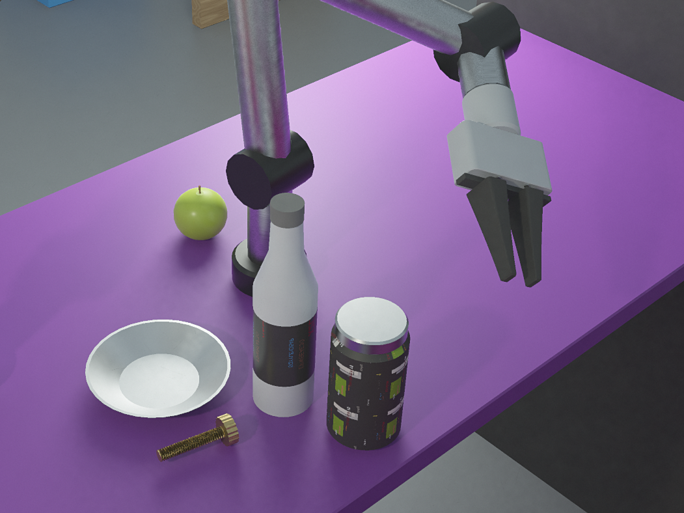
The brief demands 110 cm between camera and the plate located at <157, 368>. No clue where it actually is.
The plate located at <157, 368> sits 118.2 cm from the camera.
